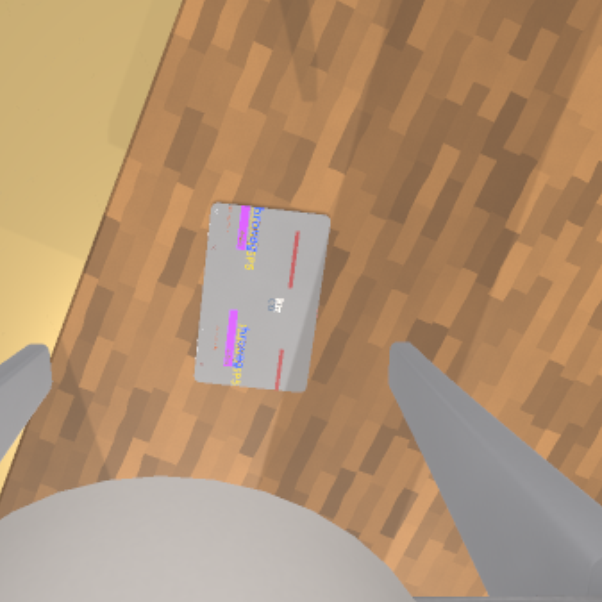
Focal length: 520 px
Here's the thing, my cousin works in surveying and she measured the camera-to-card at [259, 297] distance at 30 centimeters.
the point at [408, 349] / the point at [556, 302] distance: 16.5 centimeters
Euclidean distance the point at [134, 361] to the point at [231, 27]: 19.6 centimeters
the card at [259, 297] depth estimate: 30 centimeters
